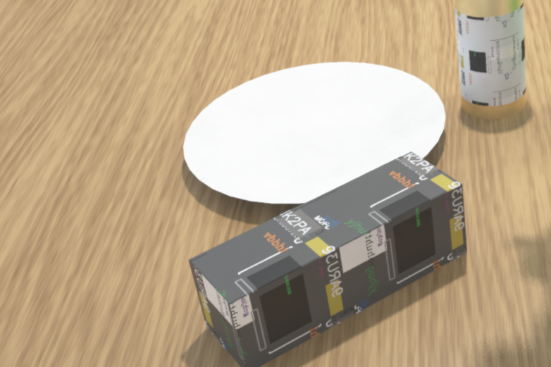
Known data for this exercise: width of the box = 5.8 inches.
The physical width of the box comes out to 5.8 inches.
